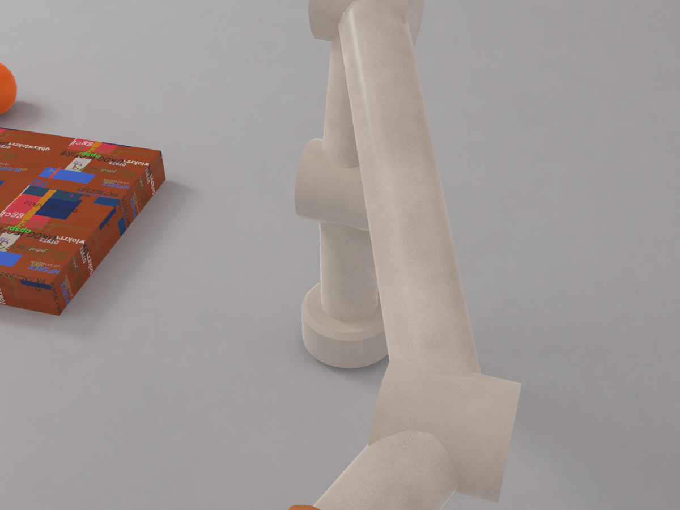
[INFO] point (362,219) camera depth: 0.507 metres
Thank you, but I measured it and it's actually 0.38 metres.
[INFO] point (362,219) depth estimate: 0.38 metres
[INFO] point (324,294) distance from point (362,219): 0.064 metres
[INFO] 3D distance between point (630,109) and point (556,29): 0.157 metres
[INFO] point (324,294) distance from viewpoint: 0.428 metres
